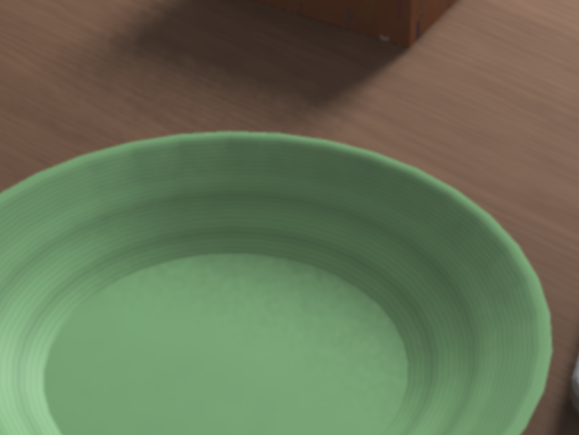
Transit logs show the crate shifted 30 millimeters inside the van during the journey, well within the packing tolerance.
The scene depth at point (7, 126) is 606 millimeters.
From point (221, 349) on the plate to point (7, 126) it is 142 millimeters.
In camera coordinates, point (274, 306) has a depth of 524 millimeters.
